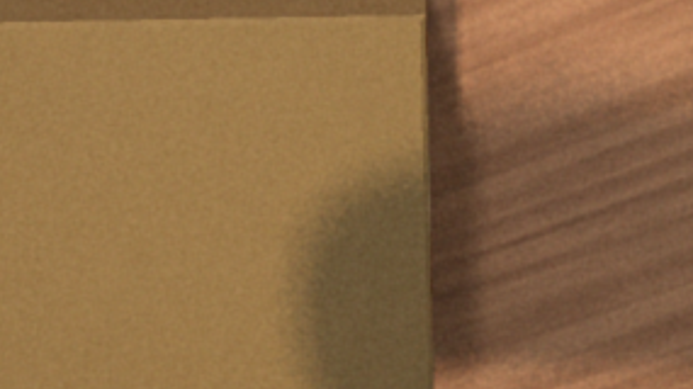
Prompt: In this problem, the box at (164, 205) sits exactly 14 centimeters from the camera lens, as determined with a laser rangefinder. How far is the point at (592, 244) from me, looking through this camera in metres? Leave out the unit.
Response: 0.164

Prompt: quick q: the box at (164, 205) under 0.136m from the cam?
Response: no

